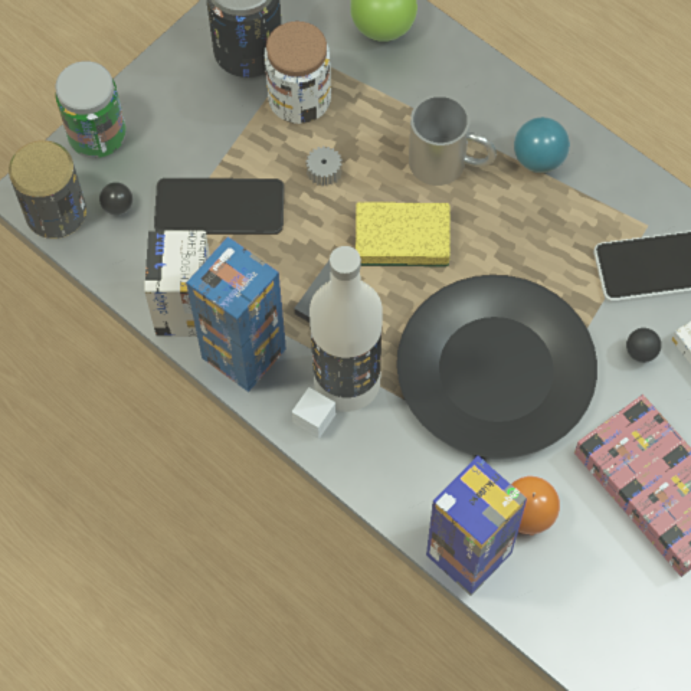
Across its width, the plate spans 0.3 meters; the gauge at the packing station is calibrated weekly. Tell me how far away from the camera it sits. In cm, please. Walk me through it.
True size ≈ 30.0 cm (from the question)
Opposite edges: (398, 366), (596, 366)
Size in the image = 596 - 398 = 198 px
Focal length ≈ 1680 px
Distance from the camera = focal length * true size / size in the image = 1680 * 30.0 / 198 = 254.5 cm
